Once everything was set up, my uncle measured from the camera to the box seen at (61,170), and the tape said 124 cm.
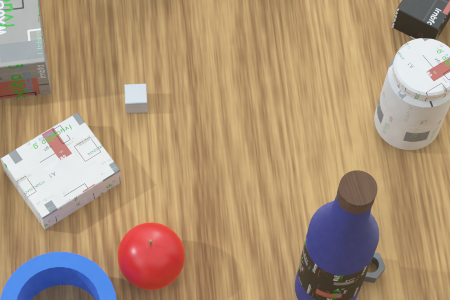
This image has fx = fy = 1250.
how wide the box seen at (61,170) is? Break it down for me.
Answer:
Depth ~ 124.0 cm (as stated)
Edge pixels: (20, 195), (101, 145)
Apparent span = sqrt((101 - 20)**2 + (195 - 145)**2) = 95 px
Real span = depth * apparent span / focal length = 124.0 * 95 / 1250 = 9.4 cm
